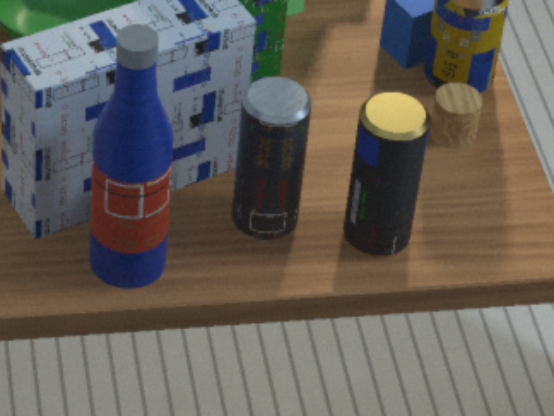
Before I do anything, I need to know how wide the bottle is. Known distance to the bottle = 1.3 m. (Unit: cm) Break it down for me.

Distance from the camera = 130.0 cm (given)
Endpoints: (92, 155), (171, 157)
Size in pixels = sqrt((171 - 92)**2 + (157 - 155)**2) = 79 px
Focal length ~ 2030 px
Actual size = distance from the camera * size in pixels / focal length = 130.0 * 79 / 2030 = 5.1 cm
